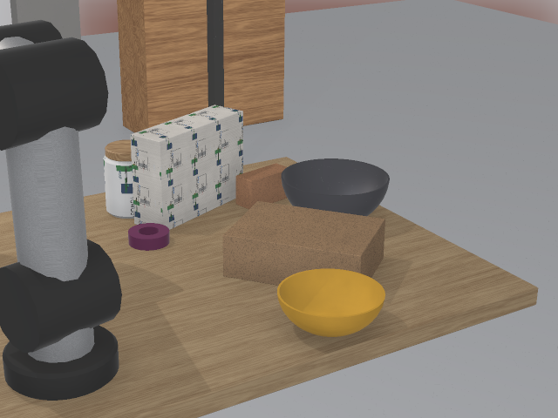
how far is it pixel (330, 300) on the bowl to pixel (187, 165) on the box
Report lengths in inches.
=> About 14.9 inches, straight-line.
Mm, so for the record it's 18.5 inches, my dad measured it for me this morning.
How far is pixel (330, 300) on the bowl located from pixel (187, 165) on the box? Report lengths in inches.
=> Straight line: 18.5 inches.
